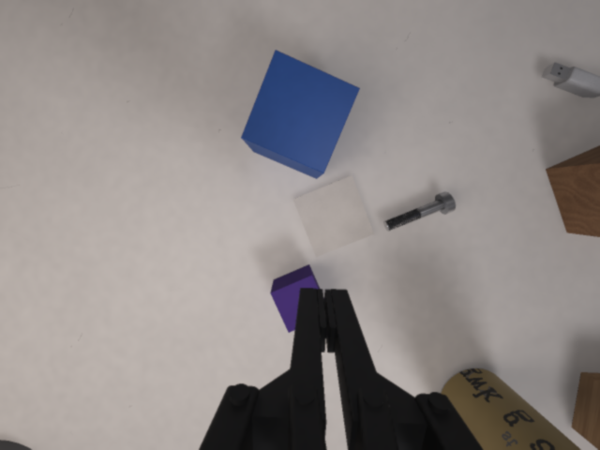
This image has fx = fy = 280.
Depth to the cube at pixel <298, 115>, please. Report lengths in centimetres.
14.6 cm
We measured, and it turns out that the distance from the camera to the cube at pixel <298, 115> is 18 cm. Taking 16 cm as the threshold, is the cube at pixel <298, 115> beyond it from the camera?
yes
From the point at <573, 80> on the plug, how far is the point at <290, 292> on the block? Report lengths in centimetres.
28.8 cm
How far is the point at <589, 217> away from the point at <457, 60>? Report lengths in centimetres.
16.9 cm
